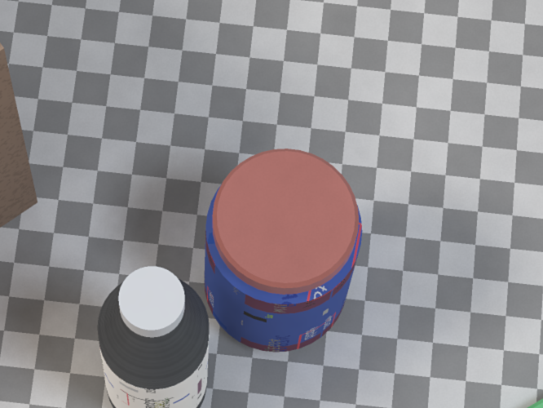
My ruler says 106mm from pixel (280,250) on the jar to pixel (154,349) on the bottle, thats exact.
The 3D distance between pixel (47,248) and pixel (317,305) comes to 221mm.
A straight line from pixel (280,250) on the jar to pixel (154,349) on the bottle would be 106mm long.
